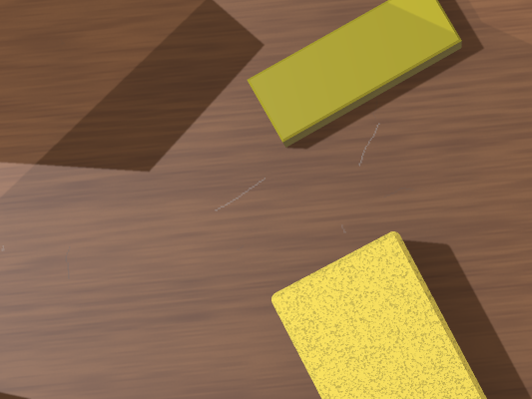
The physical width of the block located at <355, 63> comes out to 32 mm.
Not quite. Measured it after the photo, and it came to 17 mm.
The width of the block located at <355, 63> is 17 mm.
